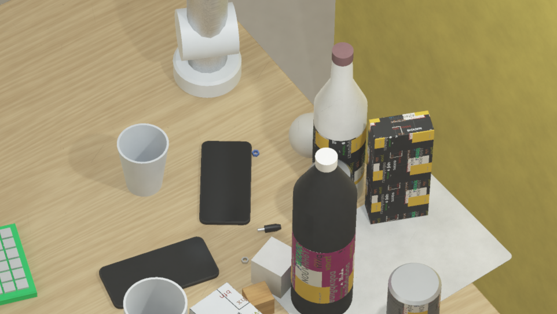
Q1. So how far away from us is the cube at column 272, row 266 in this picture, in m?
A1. Close to 4.51 metres.

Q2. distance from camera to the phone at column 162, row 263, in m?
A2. 4.56 metres, roughly.

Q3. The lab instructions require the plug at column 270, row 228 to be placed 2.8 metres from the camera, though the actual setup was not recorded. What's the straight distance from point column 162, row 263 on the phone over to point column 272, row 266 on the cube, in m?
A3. I'd say 0.17 metres.

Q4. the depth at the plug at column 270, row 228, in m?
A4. That's 4.6 metres.

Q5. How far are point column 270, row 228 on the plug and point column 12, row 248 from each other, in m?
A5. Around 0.37 metres.

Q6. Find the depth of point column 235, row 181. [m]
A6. Its depth is about 4.66 metres.

